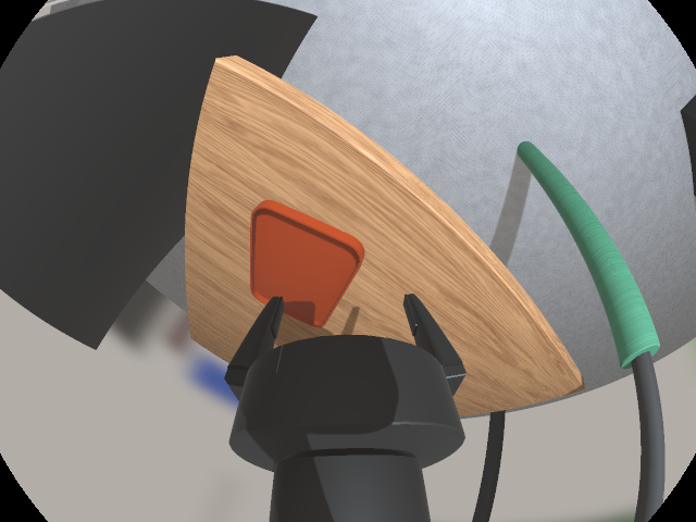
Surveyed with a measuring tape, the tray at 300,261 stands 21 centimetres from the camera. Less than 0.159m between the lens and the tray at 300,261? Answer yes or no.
No.
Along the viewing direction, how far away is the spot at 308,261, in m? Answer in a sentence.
That's 0.207m.
